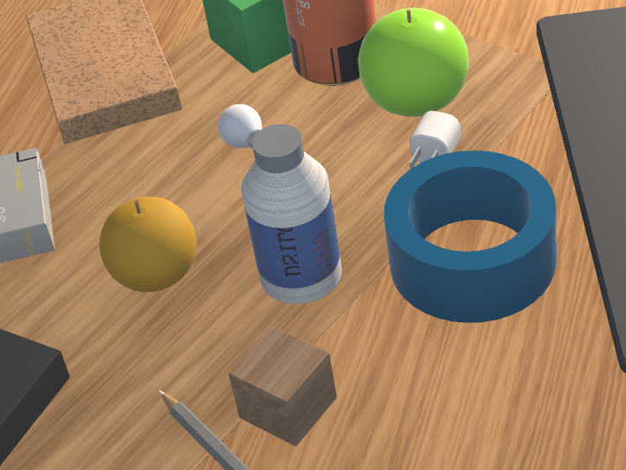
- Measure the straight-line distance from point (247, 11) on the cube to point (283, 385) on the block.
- About 34.7 cm apart.
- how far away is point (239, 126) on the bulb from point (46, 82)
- My estimate is 16.9 cm.
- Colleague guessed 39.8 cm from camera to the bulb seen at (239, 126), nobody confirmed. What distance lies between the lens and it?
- Maybe 105.1 cm.
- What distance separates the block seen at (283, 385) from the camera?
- Its depth is about 85.7 cm.
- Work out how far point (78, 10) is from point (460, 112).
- Looks like 32.5 cm.
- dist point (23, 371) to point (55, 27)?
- About 35.9 cm, straight-line.
